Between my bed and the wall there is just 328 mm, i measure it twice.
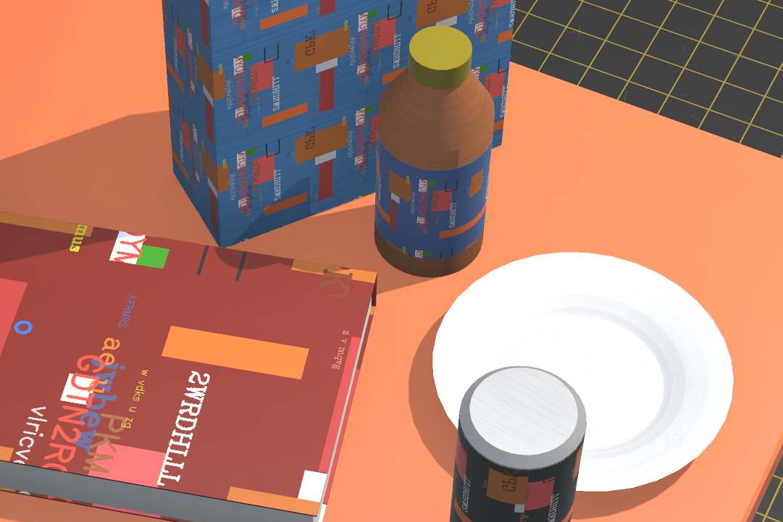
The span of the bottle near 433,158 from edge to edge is 55 mm.
